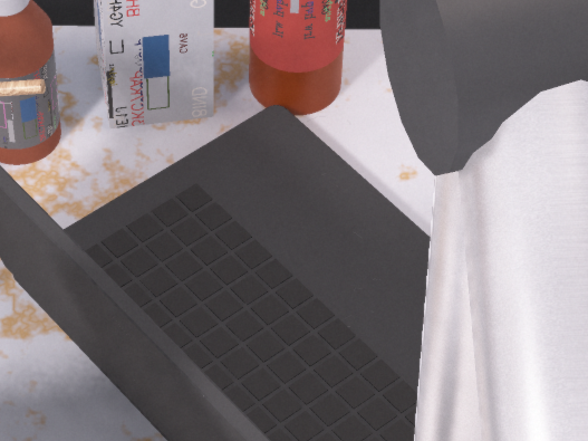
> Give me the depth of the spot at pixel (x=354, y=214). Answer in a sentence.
Along the camera's viewing axis, the spot at pixel (x=354, y=214) is 1.29 metres out.
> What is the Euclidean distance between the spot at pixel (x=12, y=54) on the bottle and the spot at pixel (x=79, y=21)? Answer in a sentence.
The vector from the spot at pixel (x=12, y=54) on the bottle to the spot at pixel (x=79, y=21) has a length of 0.62 metres.
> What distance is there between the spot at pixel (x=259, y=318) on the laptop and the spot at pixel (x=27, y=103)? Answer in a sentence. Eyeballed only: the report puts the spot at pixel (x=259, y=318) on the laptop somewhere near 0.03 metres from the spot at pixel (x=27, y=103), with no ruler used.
Taking depth into account, the spot at pixel (x=259, y=318) on the laptop and the spot at pixel (x=27, y=103) are 0.2 metres apart.
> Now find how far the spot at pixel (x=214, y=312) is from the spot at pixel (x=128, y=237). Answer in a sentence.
Measured in 3D, the distance from the spot at pixel (x=128, y=237) to the spot at pixel (x=214, y=312) is 0.08 metres.
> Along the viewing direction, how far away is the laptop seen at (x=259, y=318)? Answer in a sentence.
Measured from the camera, the laptop seen at (x=259, y=318) is 1.23 metres away.
